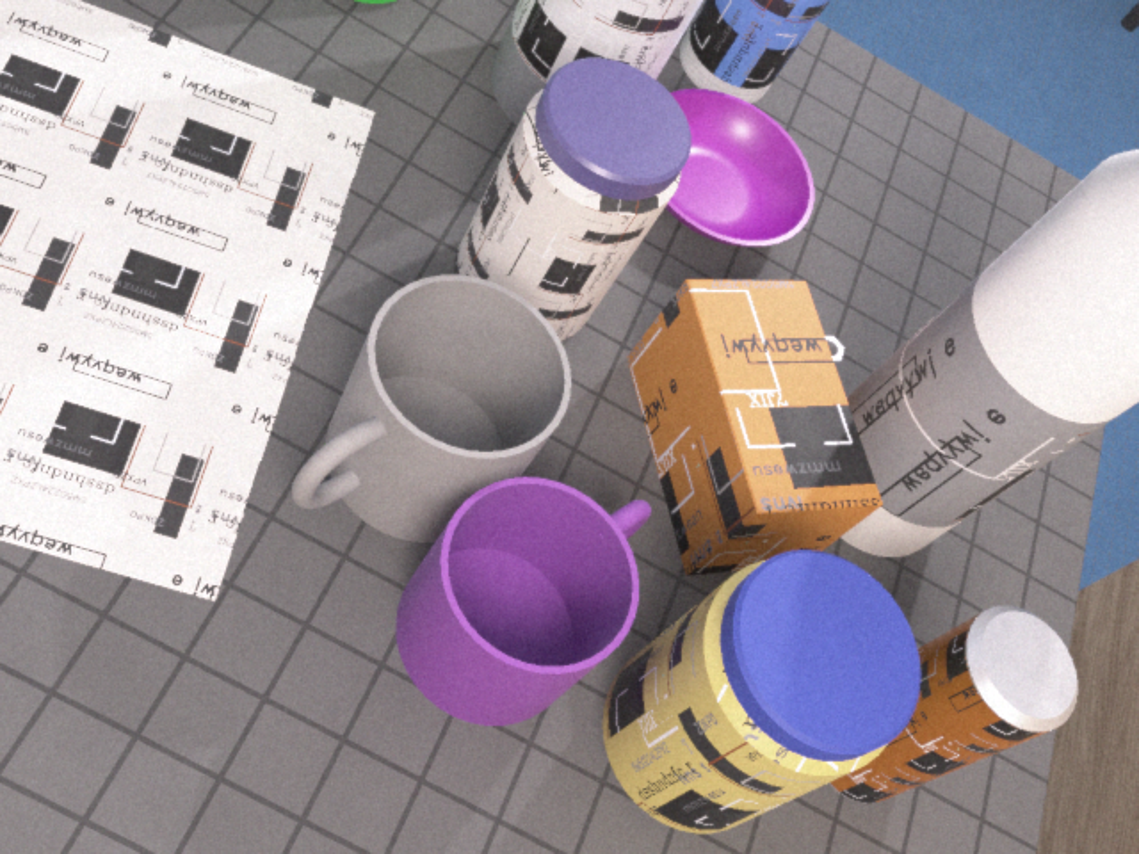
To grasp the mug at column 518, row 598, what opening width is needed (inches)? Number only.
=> 3.8
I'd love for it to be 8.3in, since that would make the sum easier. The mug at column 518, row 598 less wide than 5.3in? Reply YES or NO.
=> YES
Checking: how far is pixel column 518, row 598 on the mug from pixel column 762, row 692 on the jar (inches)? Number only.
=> 6.2
